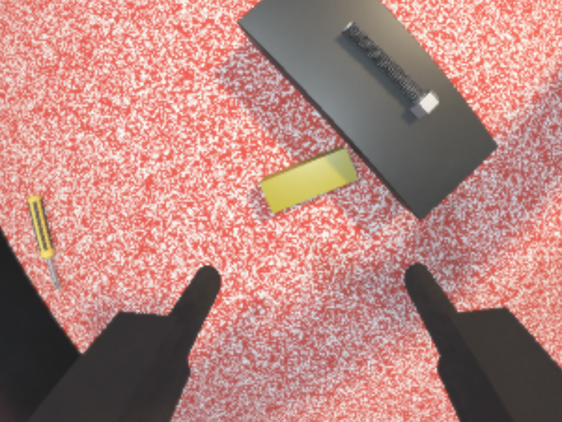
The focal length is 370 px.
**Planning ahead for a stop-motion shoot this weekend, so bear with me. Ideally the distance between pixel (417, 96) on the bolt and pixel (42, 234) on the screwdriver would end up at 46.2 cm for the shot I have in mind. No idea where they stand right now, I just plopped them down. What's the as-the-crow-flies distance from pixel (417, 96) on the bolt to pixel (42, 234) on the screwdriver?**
37.4 cm

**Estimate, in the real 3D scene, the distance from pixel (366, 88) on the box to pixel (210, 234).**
19.2 cm

